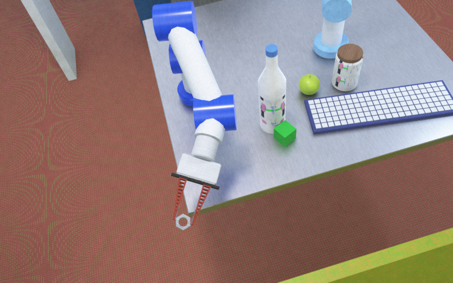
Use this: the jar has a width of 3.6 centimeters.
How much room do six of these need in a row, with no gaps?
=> 21.6 centimeters
